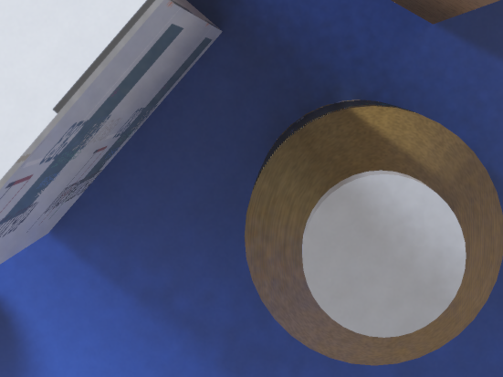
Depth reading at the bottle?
about 12.9 inches
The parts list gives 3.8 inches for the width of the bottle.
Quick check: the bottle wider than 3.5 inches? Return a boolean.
true
